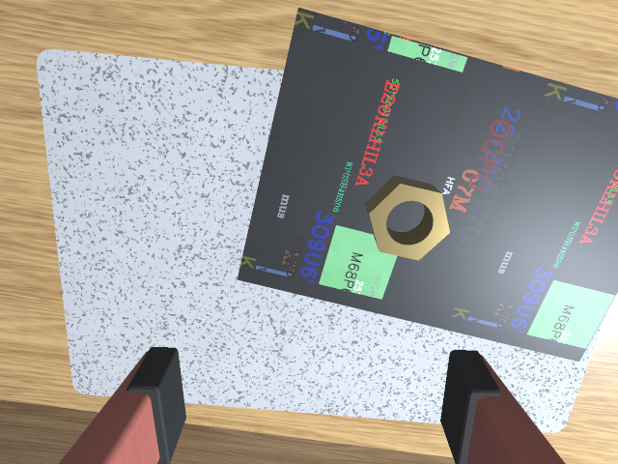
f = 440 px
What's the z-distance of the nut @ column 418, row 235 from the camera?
244 mm
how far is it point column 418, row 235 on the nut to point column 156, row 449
173 mm
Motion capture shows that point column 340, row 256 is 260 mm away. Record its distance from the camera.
260 mm
